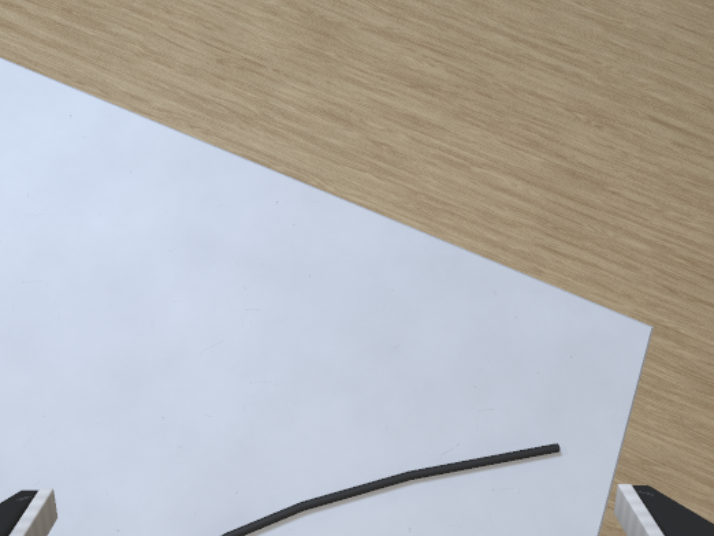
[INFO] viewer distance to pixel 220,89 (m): 1.55
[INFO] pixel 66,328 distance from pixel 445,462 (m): 0.24
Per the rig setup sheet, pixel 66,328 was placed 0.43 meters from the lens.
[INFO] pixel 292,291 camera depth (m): 0.45
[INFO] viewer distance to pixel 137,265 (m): 0.45
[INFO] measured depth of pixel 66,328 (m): 0.43
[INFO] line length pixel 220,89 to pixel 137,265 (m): 1.19
